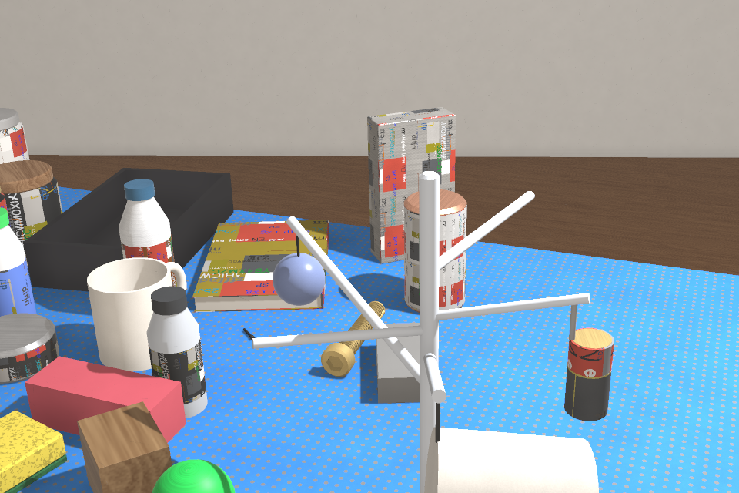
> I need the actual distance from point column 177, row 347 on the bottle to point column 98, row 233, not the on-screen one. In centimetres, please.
~46.4 cm
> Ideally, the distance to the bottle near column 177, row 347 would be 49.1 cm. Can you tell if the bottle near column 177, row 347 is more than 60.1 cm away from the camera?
yes
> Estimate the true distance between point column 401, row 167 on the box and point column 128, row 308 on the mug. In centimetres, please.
~36.2 cm
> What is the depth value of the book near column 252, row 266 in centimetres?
~107.5 cm
